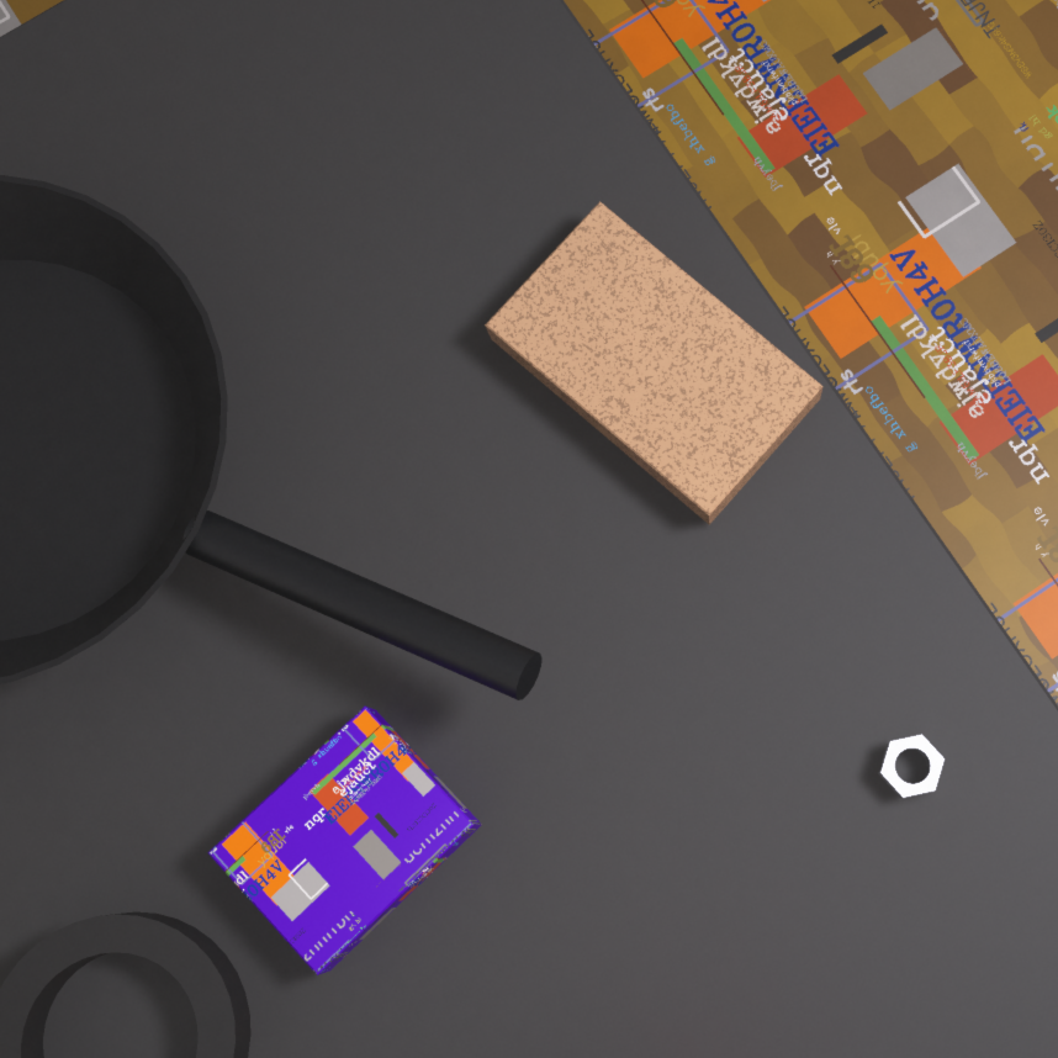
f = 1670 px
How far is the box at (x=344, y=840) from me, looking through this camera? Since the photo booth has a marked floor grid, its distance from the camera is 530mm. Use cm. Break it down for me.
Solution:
Depth ≈ 53.0 cm (as stated)
There's nothing to calculate: the depth is 53.0 cm.
